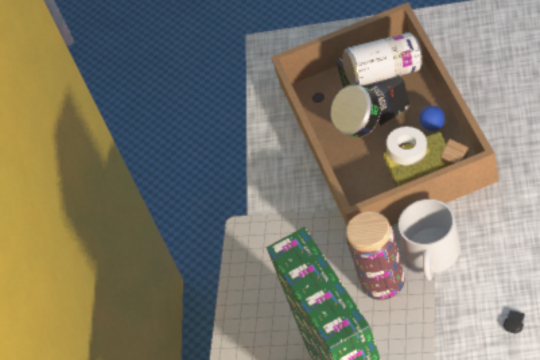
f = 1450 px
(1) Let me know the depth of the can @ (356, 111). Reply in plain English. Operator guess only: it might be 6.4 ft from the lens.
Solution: It's roughly 7.9 ft from the lens.
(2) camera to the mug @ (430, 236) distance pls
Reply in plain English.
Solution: Roughly 7.7 ft.
